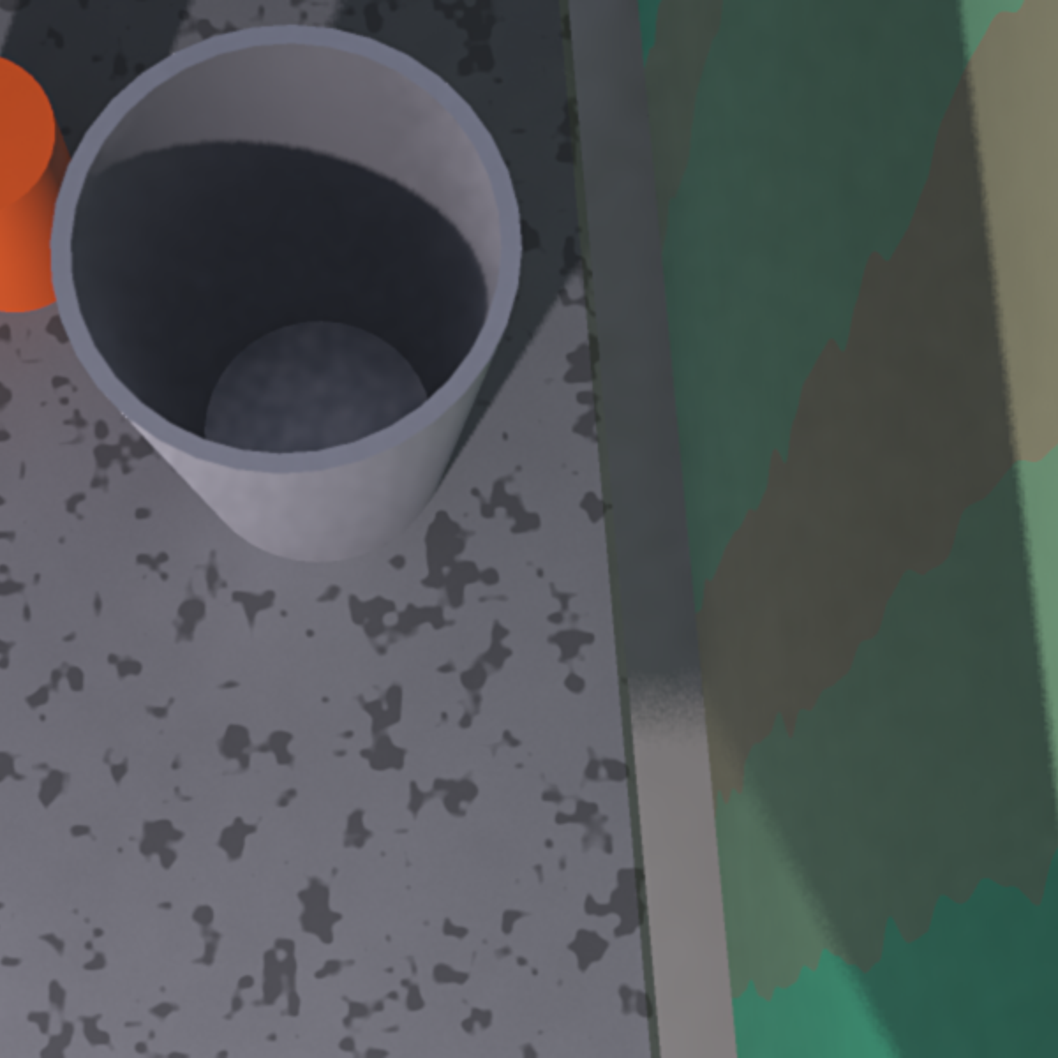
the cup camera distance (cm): 48
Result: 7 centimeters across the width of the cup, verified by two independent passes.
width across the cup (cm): 7
